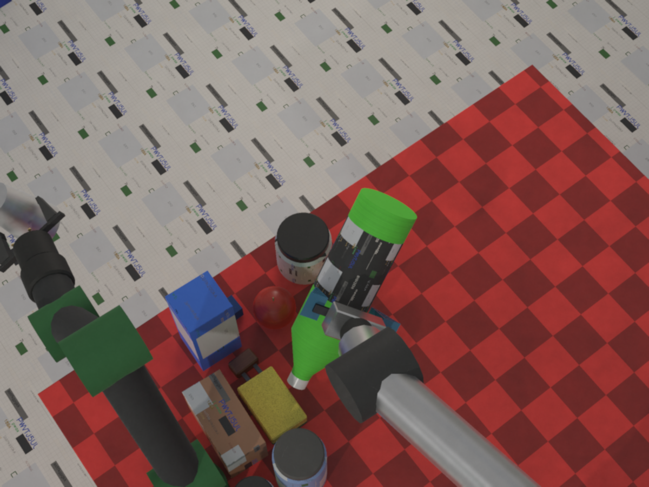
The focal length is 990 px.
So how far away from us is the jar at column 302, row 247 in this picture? Approx. 149.6 centimetres
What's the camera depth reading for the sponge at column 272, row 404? Approx. 146 centimetres
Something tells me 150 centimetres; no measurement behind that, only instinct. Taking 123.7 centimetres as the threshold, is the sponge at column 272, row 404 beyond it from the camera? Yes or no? Yes
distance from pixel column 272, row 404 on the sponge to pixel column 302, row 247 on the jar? Approx. 23.9 centimetres
